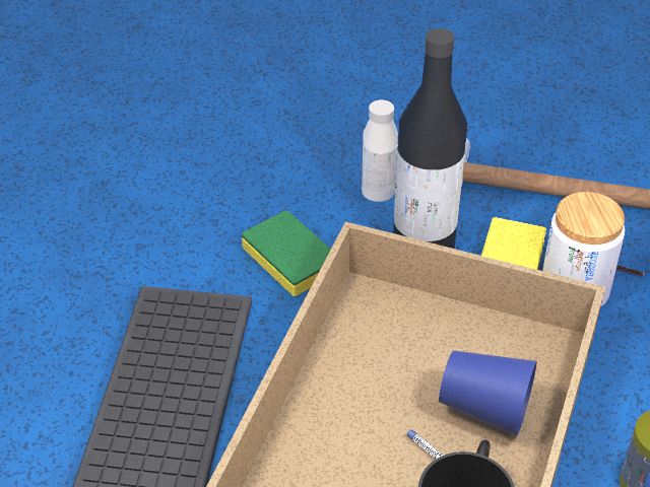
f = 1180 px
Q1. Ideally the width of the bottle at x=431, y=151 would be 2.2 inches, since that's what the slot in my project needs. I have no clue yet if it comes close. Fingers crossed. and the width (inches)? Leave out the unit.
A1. 2.9

